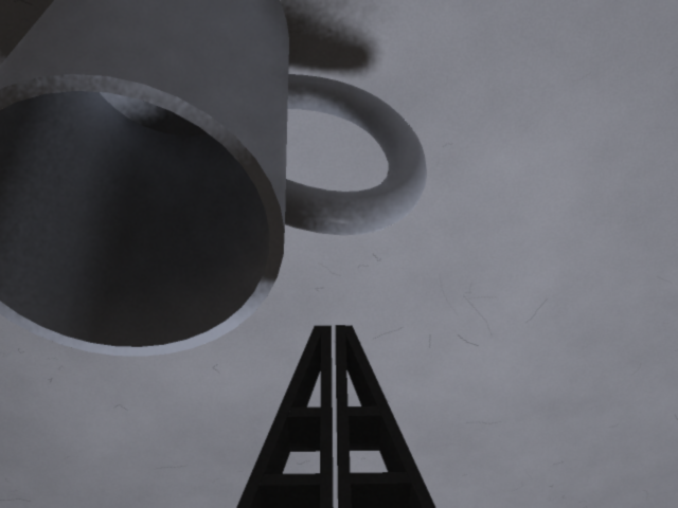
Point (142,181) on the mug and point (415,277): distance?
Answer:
0.121 meters
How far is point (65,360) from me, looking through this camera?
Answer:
0.302 meters
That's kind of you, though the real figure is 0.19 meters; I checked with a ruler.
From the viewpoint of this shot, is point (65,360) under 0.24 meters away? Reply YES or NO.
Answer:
YES
